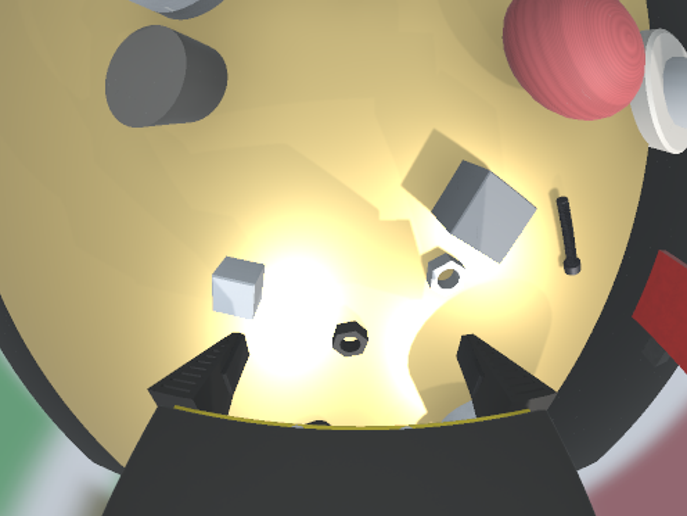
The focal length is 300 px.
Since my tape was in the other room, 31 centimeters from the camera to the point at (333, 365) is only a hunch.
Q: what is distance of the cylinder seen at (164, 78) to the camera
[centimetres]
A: 7.9 centimeters
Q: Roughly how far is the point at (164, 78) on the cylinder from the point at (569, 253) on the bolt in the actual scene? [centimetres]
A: 22.4 centimeters
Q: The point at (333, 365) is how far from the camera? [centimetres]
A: 19.2 centimeters
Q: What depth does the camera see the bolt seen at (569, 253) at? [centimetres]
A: 14.5 centimeters
